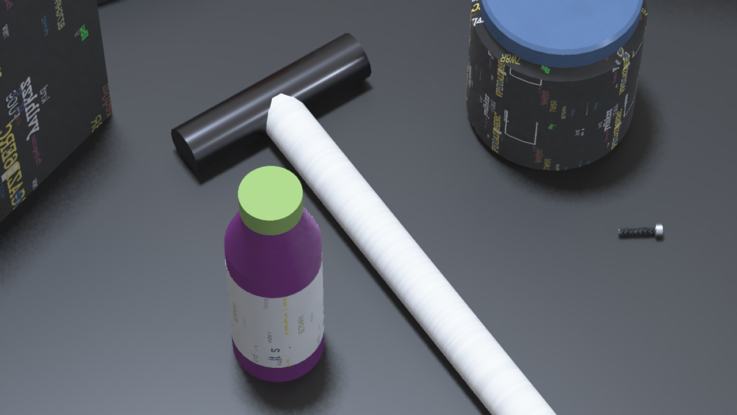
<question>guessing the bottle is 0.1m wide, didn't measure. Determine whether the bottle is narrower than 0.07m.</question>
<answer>Yes.</answer>
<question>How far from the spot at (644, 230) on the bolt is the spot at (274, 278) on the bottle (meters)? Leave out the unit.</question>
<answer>0.23</answer>
